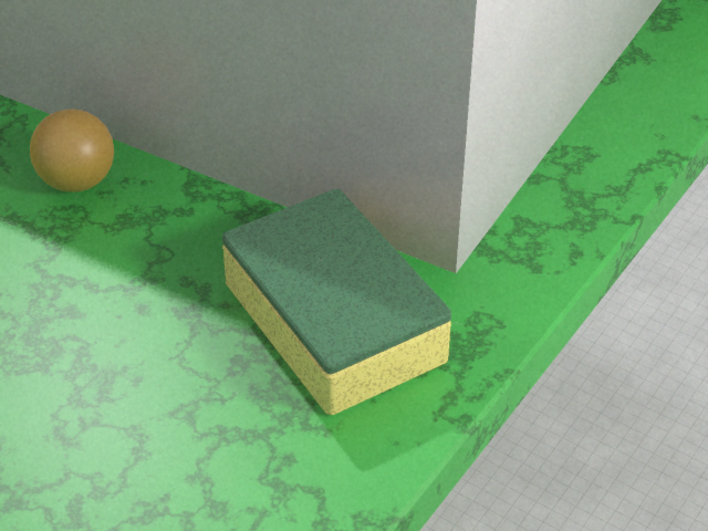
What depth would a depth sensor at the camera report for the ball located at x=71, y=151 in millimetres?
709 mm

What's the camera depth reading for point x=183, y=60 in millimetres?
702 mm

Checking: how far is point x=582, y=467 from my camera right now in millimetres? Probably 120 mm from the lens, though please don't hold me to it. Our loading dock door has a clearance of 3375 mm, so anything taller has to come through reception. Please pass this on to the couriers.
1540 mm

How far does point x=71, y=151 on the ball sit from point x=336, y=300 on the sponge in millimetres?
170 mm

